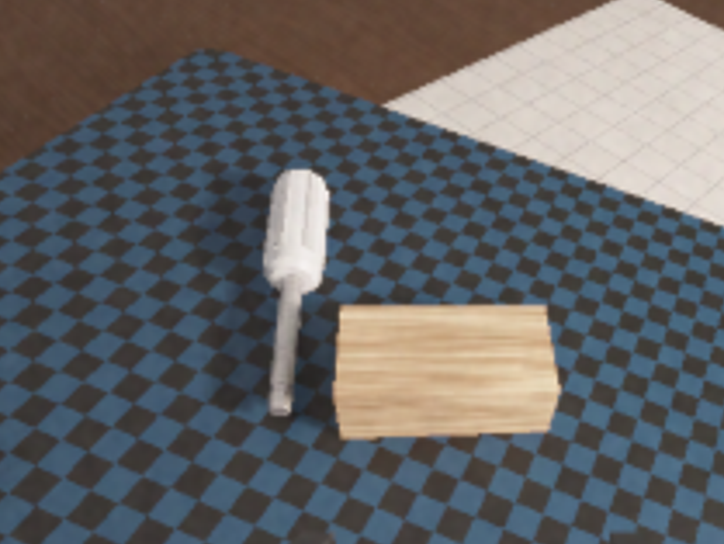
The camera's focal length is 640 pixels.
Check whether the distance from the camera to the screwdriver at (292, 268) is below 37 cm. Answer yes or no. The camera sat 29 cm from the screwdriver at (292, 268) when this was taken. Yes
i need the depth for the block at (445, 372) The camera is 23 cm from the block at (445, 372).
